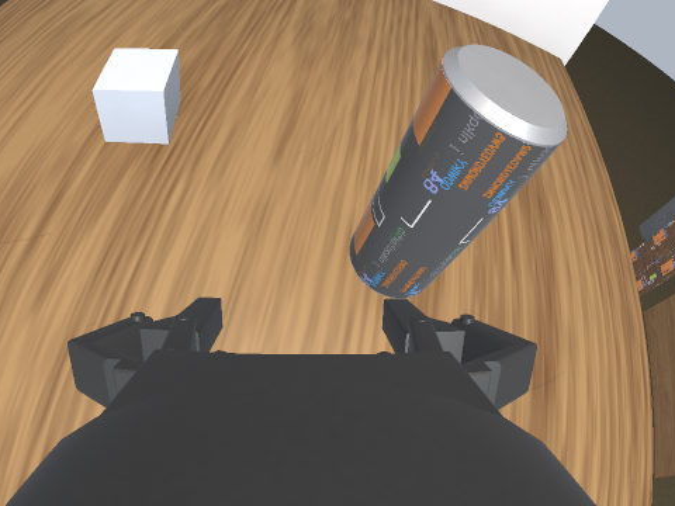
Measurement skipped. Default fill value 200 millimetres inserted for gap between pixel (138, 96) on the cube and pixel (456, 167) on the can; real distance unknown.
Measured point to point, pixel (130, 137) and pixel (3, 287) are 124 millimetres apart.
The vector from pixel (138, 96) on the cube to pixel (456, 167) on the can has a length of 182 millimetres.
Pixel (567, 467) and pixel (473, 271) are 141 millimetres apart.
